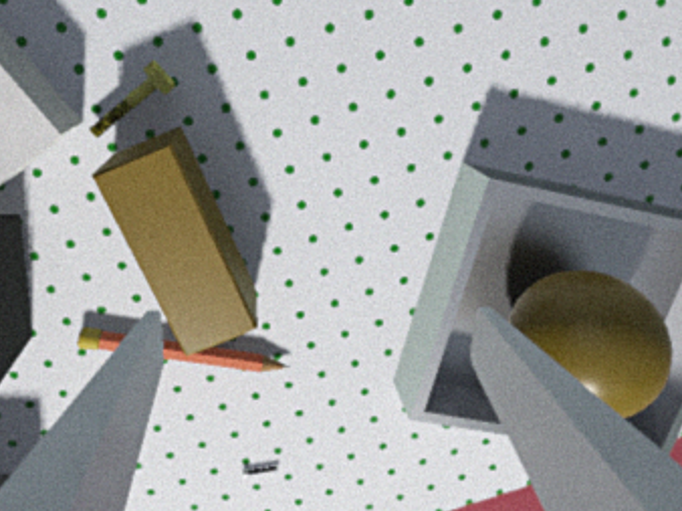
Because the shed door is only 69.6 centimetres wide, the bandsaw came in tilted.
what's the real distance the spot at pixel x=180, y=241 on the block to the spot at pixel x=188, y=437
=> about 13.3 centimetres
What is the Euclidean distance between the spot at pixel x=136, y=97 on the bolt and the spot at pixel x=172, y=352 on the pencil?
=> about 12.3 centimetres
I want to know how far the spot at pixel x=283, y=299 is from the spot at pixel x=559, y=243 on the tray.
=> about 13.9 centimetres
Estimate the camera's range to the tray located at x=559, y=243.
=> about 30.3 centimetres
